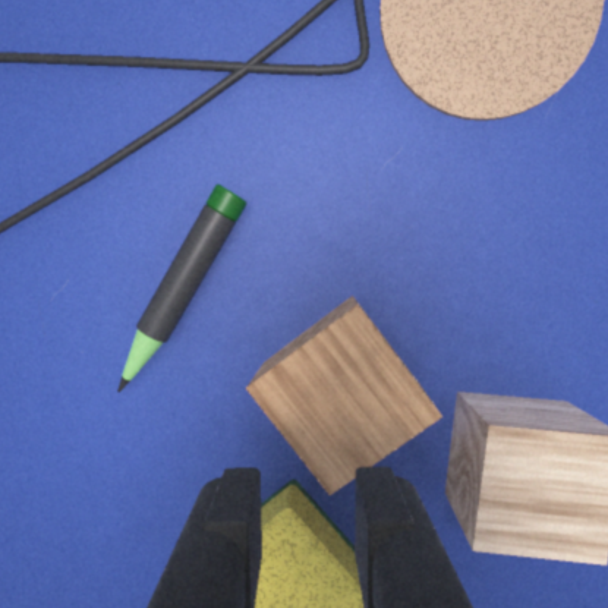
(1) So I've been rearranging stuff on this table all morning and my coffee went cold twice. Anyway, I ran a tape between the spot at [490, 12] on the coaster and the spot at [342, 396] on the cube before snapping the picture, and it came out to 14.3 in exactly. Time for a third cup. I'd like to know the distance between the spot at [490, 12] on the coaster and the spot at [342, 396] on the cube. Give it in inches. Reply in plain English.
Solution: Based on your figure, 14.3 in.
